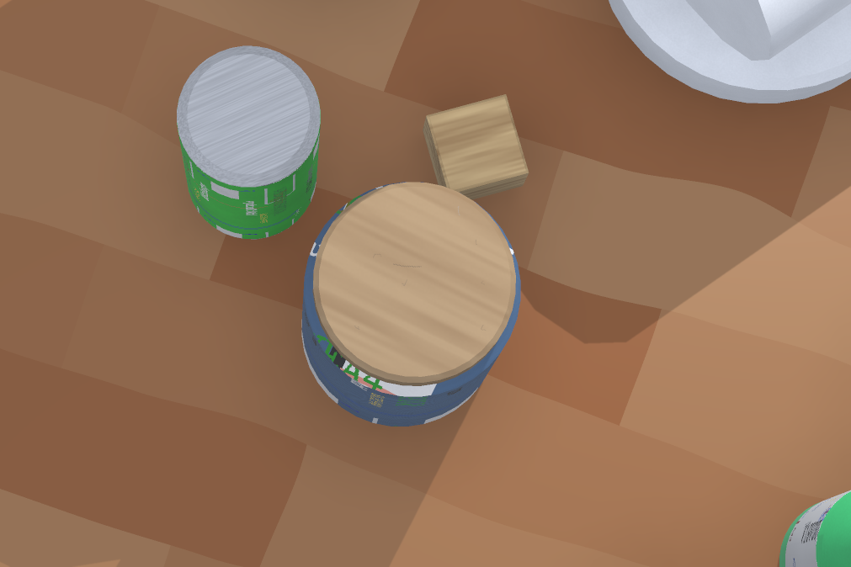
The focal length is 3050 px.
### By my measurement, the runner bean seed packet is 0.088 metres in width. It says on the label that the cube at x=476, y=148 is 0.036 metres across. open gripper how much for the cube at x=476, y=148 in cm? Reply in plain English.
3.6 cm wide.

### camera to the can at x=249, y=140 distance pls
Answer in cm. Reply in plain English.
The camera is 112.5 cm from the can at x=249, y=140.

